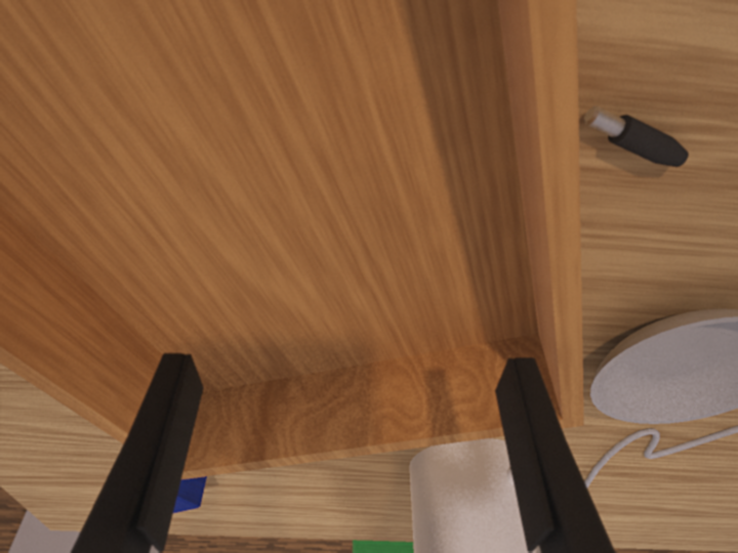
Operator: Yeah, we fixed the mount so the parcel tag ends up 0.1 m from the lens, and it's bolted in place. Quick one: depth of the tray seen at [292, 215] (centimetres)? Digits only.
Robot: 17.2
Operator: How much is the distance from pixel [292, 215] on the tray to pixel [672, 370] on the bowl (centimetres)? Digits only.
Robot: 19.3
